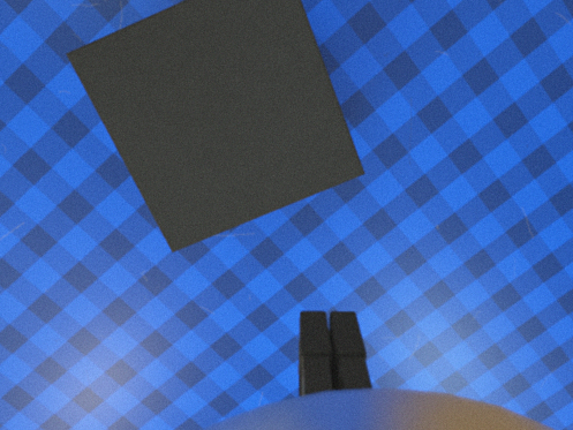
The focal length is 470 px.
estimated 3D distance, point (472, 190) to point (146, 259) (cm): 17.6
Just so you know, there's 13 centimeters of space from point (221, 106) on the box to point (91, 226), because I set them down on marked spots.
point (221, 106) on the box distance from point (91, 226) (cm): 13
